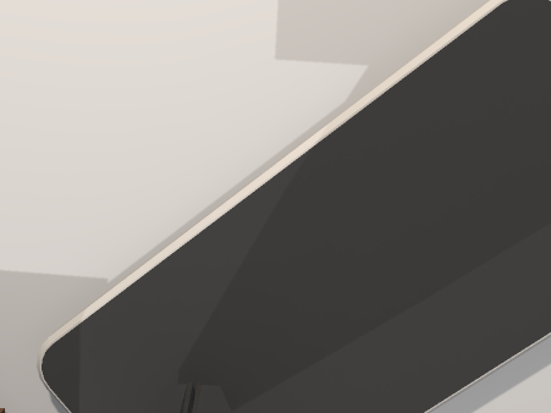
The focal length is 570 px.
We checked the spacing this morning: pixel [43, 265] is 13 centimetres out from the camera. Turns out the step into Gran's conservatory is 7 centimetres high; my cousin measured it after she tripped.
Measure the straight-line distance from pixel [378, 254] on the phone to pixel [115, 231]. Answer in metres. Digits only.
0.059

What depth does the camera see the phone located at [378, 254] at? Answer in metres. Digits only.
0.123

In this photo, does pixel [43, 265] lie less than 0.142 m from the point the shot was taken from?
Yes.

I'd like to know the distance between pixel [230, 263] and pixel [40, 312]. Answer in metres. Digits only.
0.049

